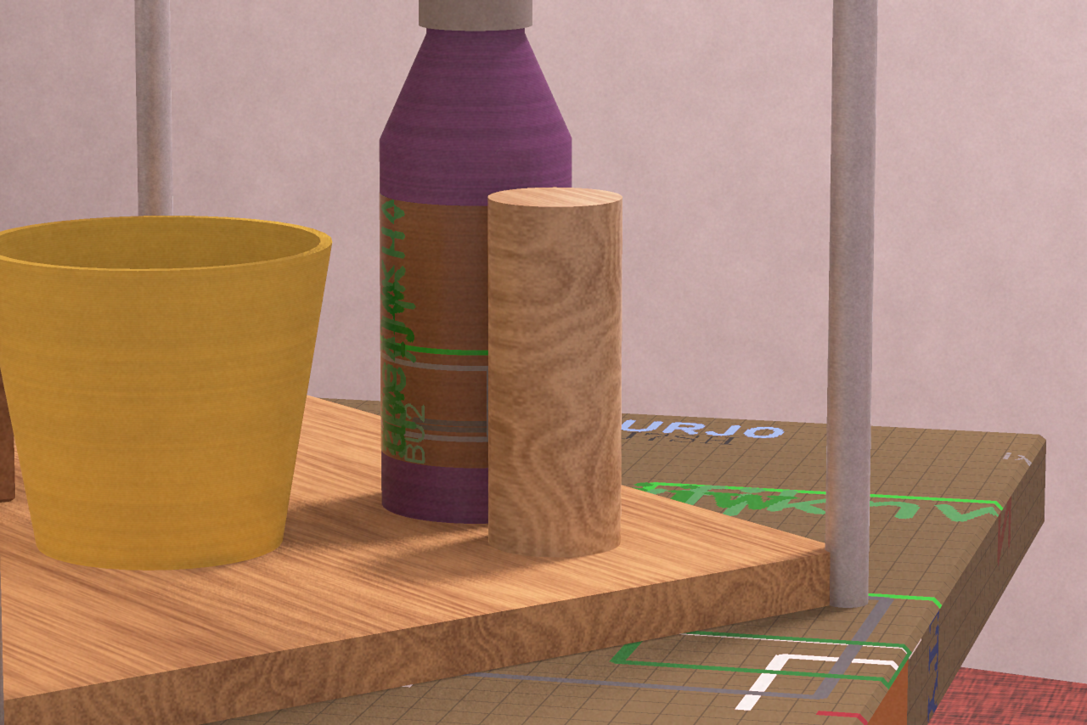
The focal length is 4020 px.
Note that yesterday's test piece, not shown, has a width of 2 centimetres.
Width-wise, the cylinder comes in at 3.4 centimetres.
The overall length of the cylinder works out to 9.4 centimetres.
